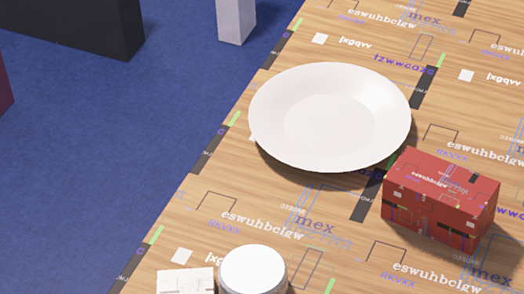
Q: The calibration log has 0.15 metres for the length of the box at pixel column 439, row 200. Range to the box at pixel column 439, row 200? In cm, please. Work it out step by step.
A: Physical size ≈ 15.0 cm (from the question)
Edge pixels: (385, 176), (493, 221)
Size in the image = √((493 - 385)² + (221 - 176)²) = 117 px
Focal length ≈ 1030 px
Depth = focal length × physical size / size in the image = 1030 × 15.0 / 117 = 132.1 cm
